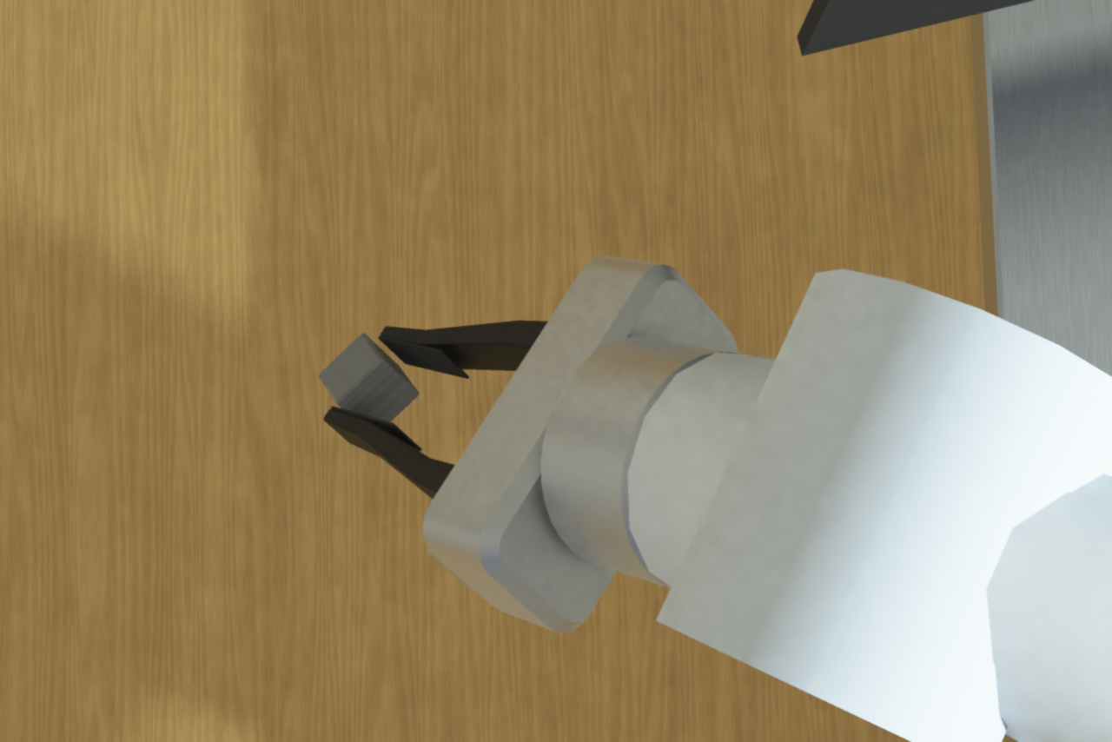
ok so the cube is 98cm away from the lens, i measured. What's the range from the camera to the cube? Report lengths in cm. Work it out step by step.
Depth ≈ 98.0 cm (as stated)
Answer: 98.0 cm
